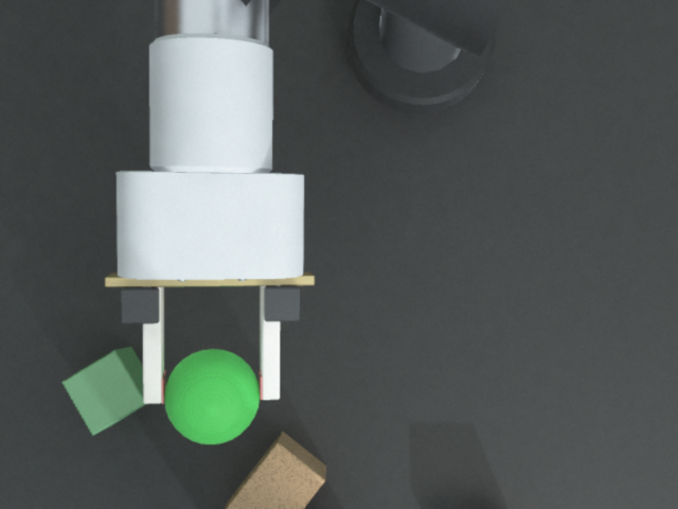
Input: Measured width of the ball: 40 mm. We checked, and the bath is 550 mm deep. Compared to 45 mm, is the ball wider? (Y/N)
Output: N.
